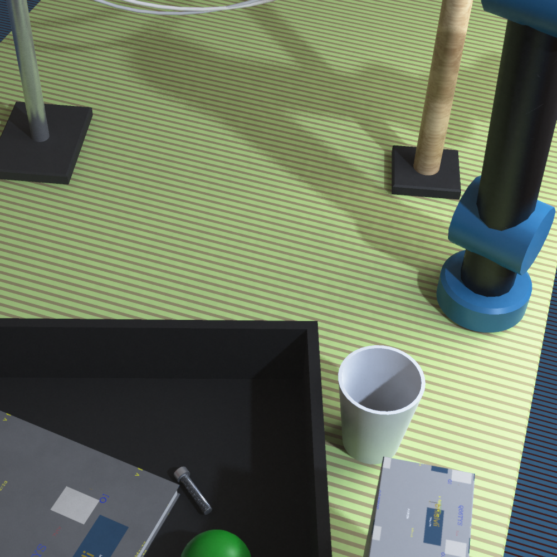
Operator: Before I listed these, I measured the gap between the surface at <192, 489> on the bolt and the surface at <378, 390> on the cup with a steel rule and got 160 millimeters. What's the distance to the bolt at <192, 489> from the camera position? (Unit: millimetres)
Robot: 715 millimeters
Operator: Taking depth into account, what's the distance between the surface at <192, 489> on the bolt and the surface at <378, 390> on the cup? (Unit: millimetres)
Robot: 160 millimeters
